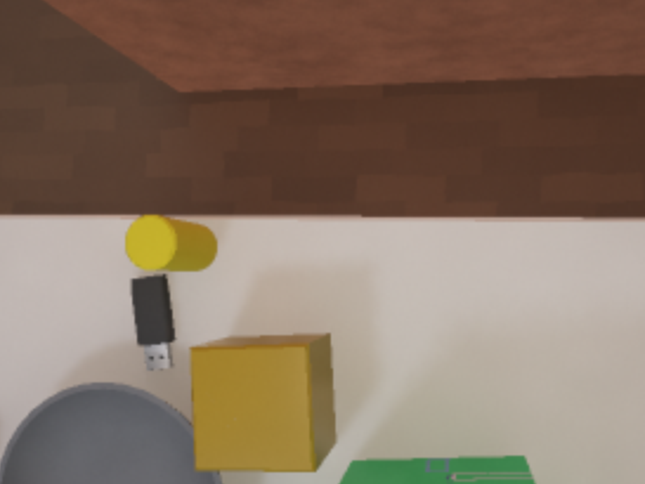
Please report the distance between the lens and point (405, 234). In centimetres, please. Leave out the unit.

30.2

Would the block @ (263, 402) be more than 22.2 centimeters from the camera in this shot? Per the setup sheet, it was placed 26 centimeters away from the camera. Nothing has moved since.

Yes.

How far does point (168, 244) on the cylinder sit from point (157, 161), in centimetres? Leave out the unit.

110.4

